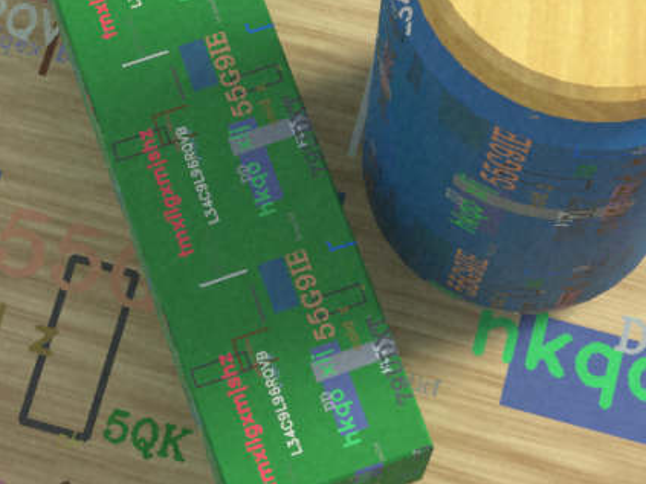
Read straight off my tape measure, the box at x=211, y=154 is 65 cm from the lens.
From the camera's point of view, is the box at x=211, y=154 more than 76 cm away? nope
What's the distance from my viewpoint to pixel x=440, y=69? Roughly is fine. ~53 cm
